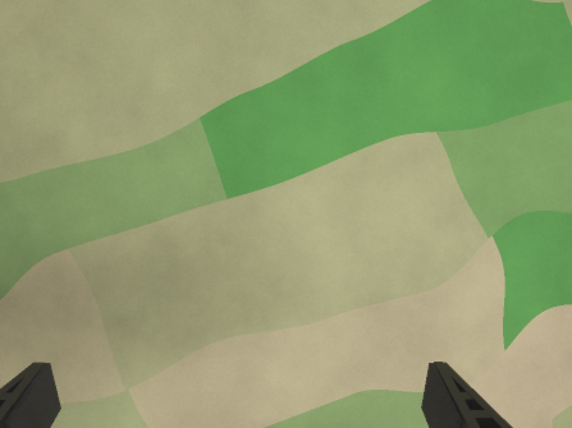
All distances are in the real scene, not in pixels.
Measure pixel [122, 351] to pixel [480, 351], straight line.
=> approximately 17.7 centimetres
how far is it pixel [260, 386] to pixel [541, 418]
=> approximately 14.8 centimetres
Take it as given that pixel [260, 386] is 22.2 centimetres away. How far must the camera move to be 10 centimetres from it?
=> 12.2 centimetres
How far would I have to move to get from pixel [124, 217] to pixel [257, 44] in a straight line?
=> approximately 10 centimetres
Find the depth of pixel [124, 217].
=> approximately 21.1 centimetres
